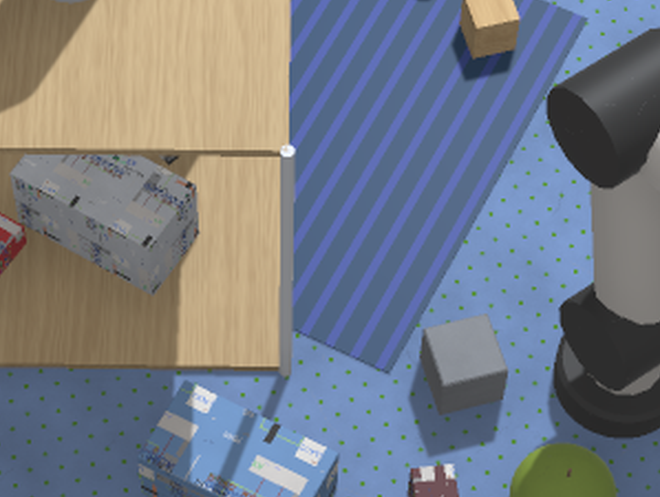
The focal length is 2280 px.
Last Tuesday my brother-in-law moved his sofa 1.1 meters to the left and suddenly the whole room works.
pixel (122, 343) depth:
1.7 meters
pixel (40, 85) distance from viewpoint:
1.5 meters
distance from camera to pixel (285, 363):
1.7 meters
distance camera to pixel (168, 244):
1.7 meters
